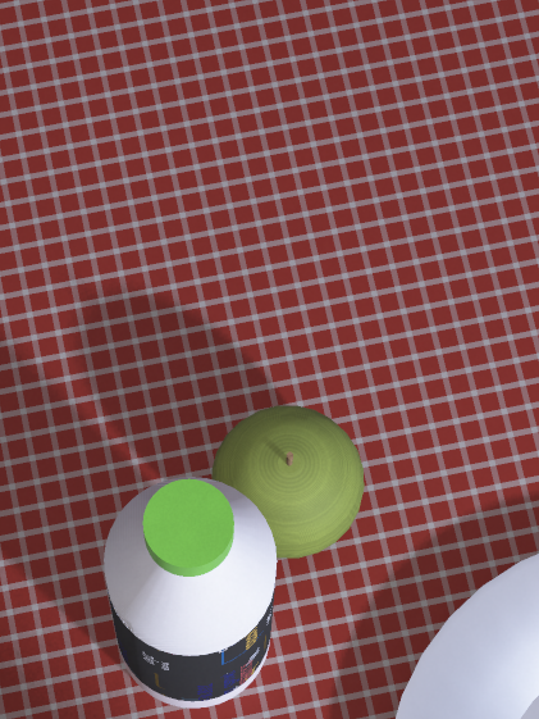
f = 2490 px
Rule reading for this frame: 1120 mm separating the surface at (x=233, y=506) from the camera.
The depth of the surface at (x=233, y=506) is 1120 mm.
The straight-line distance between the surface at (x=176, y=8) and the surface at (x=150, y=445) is 255 mm.
